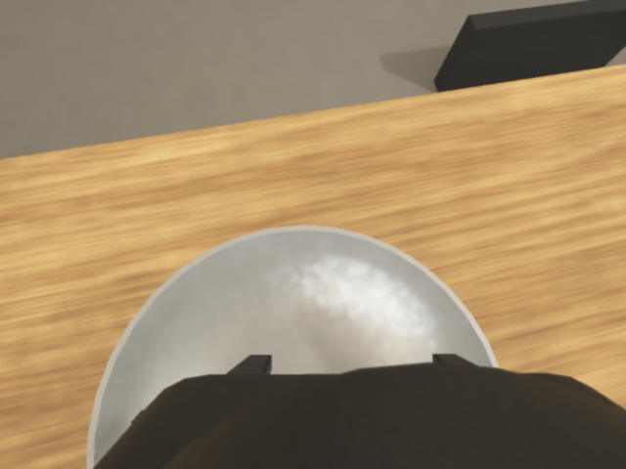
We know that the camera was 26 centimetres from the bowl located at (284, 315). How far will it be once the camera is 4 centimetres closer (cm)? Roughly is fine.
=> 22 centimetres
